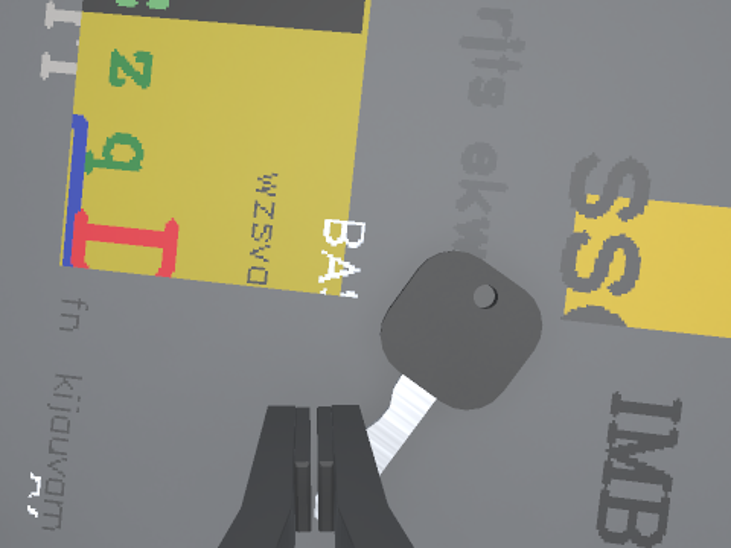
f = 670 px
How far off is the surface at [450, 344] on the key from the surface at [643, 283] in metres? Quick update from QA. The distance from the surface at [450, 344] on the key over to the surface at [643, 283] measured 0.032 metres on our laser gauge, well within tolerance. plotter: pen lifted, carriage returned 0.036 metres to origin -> 0.032
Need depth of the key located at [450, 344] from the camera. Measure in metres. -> 0.107
